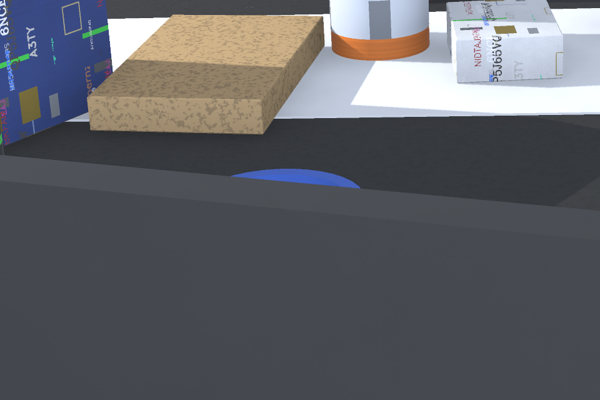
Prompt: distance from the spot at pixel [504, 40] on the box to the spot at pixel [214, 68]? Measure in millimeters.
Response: approx. 188 mm

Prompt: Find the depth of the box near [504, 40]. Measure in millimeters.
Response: approx. 1052 mm

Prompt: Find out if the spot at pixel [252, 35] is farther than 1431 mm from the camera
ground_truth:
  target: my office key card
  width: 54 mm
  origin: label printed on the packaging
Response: no

